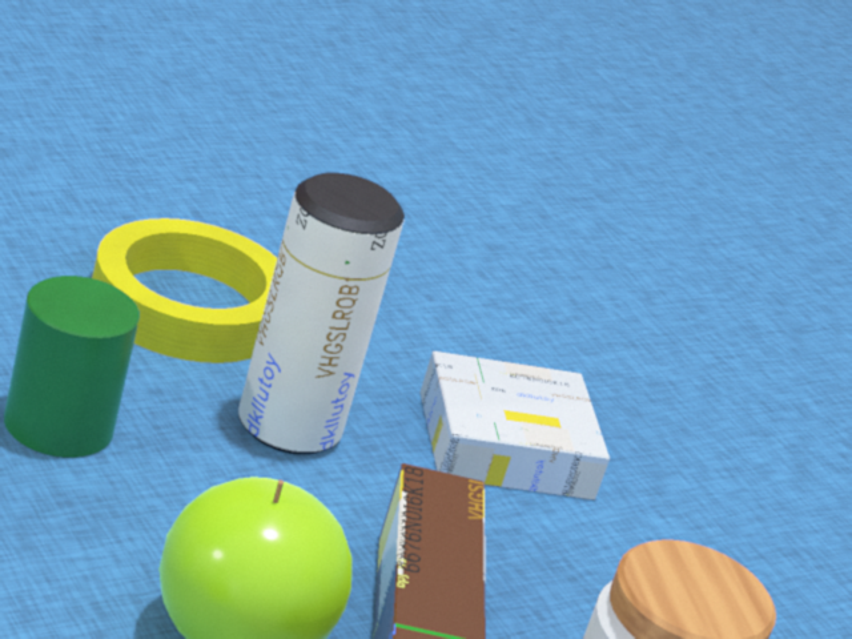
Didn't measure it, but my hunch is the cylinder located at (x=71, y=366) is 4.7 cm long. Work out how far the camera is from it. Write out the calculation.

True size ≈ 8.4 cm
Endpoints: (53, 456), (88, 278)
Size in pixels = √((88 - 53)² + (456 - 278)²) = 181 px
Focal length ≈ 2170 px
Distance from the camera = focal length × true size / size in pixels = 2170 × 8.4 / 181 = 100.7 cm
